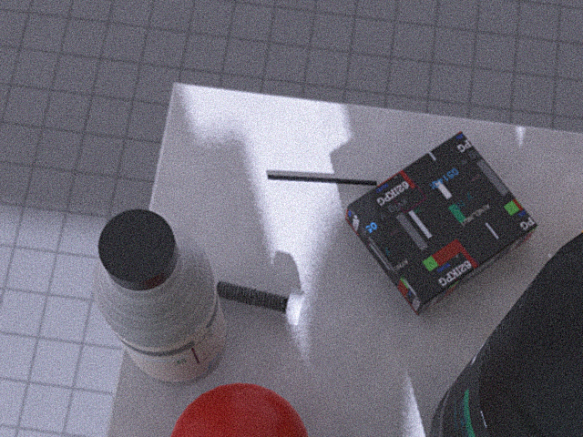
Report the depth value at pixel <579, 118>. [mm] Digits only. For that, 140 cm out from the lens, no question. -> 1400
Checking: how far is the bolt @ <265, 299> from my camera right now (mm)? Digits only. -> 567
